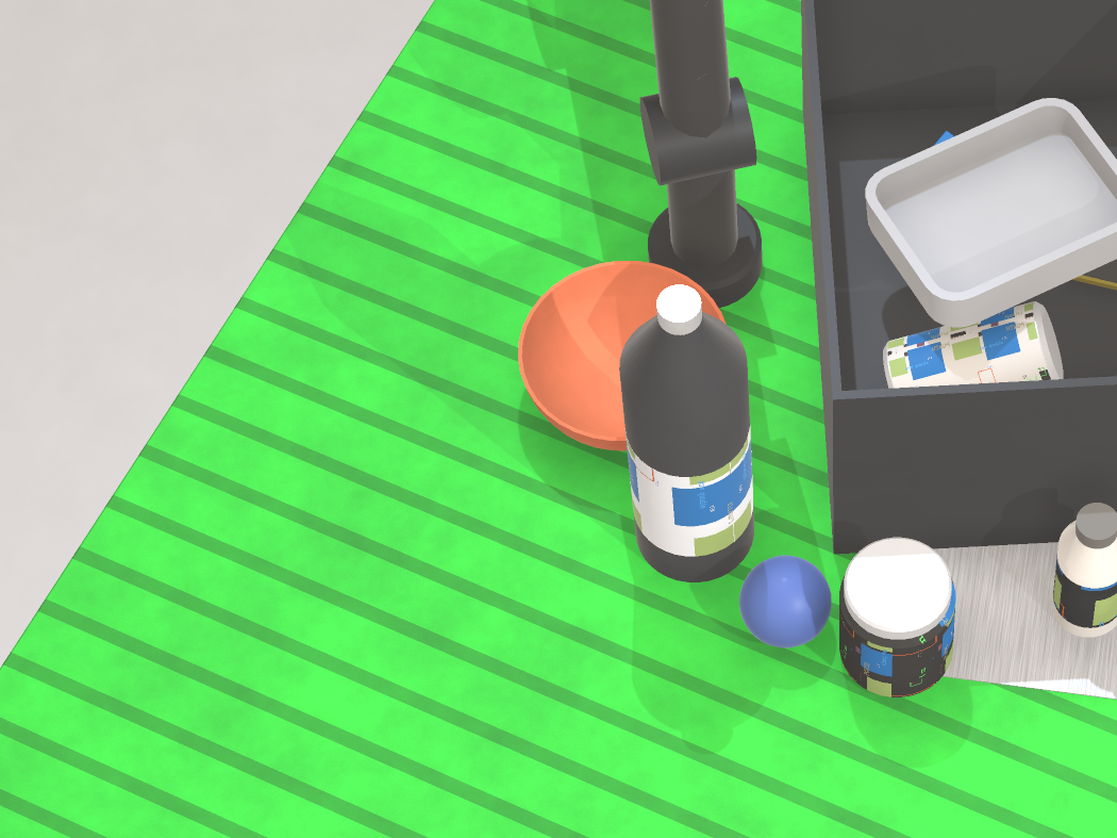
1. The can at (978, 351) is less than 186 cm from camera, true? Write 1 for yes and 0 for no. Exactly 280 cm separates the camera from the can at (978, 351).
0
